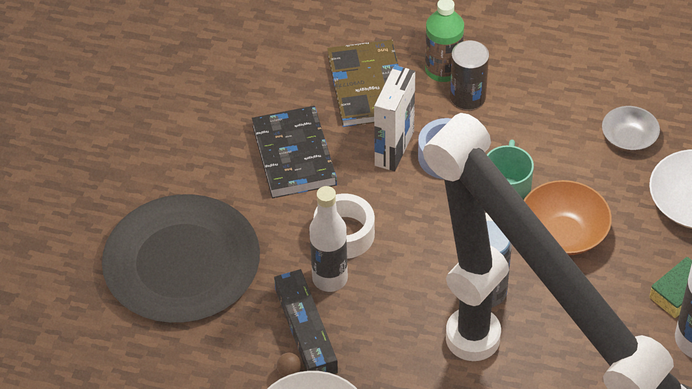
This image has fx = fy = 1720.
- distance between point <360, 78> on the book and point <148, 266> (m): 0.5
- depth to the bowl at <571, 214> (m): 3
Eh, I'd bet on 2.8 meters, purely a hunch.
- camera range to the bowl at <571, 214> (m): 3
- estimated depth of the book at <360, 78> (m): 3.2
